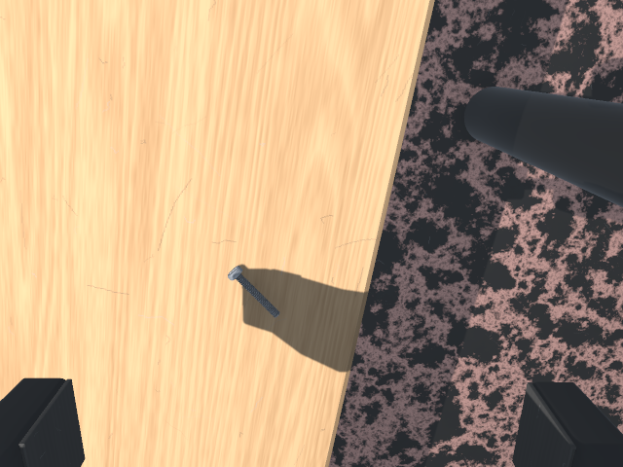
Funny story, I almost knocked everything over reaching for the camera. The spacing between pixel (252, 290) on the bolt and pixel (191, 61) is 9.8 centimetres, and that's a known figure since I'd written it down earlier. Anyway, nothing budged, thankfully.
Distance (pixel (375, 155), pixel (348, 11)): 5.6 centimetres.
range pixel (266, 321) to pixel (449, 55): 87.5 centimetres.
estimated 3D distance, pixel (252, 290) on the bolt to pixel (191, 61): 9.8 centimetres.
